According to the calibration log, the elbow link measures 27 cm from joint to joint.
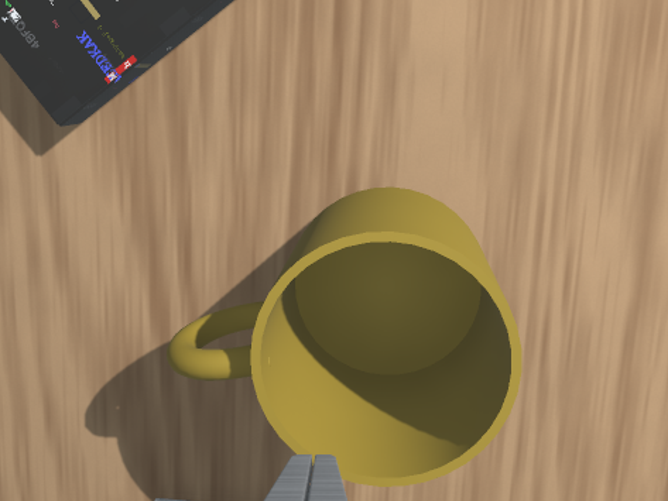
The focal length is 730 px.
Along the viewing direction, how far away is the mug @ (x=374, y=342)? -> 29.9 cm
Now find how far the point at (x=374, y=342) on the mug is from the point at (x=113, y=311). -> 11 cm
